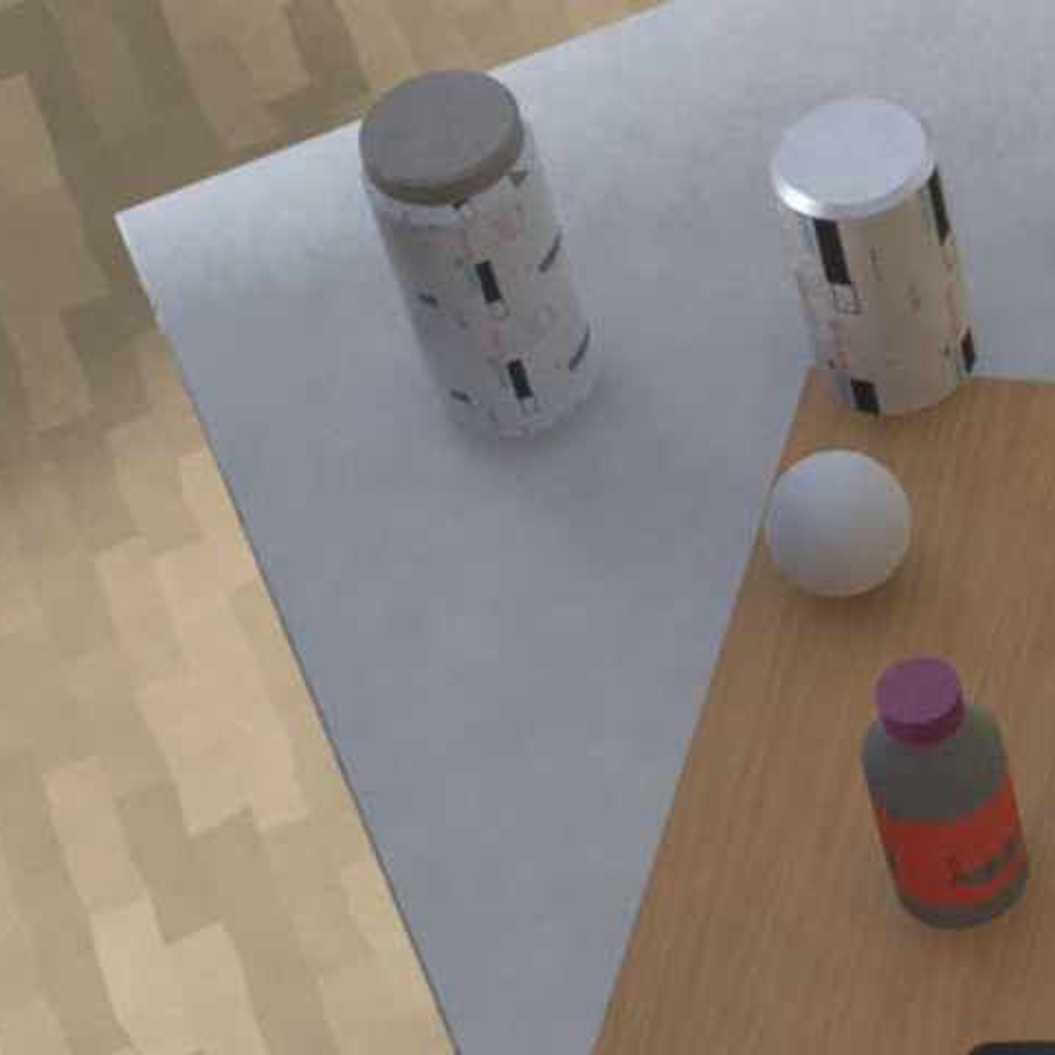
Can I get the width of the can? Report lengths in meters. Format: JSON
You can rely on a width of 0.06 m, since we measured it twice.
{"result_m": 0.06}

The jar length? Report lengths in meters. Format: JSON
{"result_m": 0.15}

